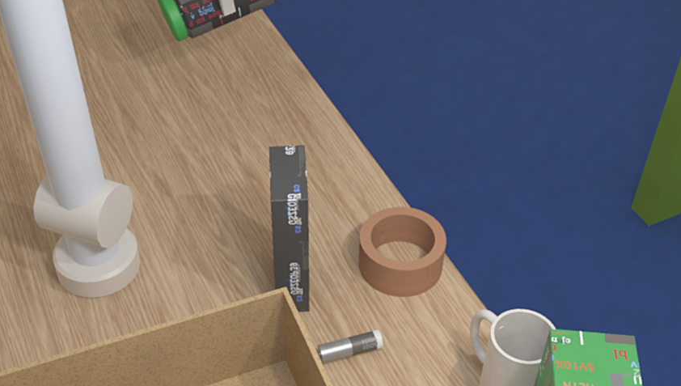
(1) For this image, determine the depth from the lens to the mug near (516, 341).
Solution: roughly 97.3 centimetres
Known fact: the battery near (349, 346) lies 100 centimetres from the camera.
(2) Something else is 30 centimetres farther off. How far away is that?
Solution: 130 centimetres
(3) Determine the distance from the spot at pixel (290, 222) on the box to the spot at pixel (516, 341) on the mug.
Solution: roughly 26.1 centimetres
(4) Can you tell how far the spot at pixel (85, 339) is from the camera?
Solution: roughly 102.4 centimetres
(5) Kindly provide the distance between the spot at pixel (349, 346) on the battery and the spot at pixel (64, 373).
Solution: roughly 29.6 centimetres
